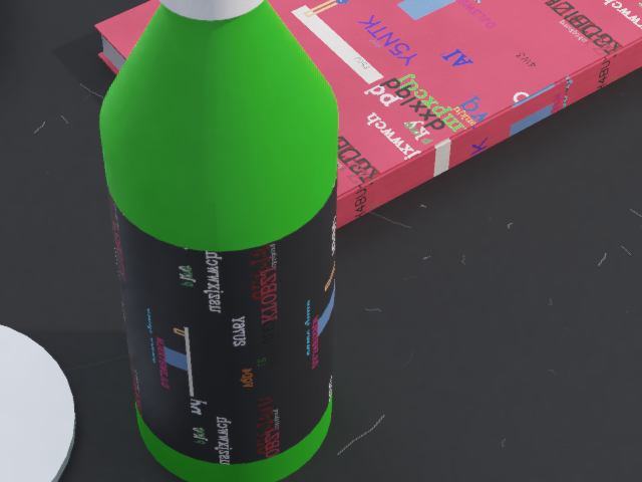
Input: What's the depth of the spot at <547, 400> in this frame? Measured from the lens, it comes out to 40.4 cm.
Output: 40.4 cm
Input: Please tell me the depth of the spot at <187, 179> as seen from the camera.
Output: Roughly 31 cm
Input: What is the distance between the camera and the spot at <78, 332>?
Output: Roughly 41.7 cm
